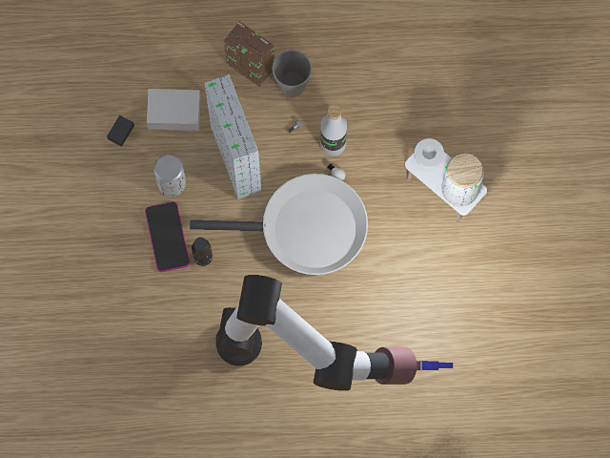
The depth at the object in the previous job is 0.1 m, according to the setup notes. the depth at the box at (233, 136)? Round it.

approximately 4.2 m

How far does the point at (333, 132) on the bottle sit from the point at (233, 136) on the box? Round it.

approximately 0.3 m

